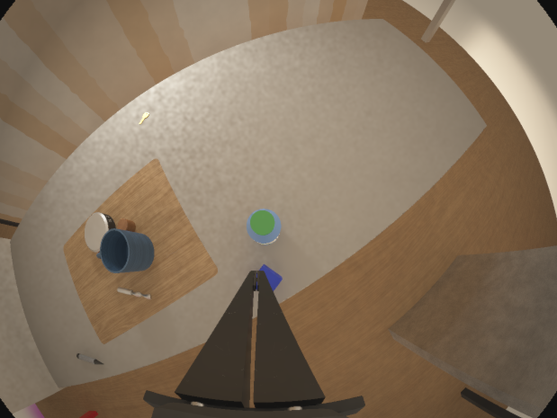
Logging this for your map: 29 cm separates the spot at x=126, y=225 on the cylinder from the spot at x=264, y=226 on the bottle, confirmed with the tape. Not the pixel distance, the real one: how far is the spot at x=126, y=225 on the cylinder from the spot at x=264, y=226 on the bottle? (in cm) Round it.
Straight line: 29 cm.
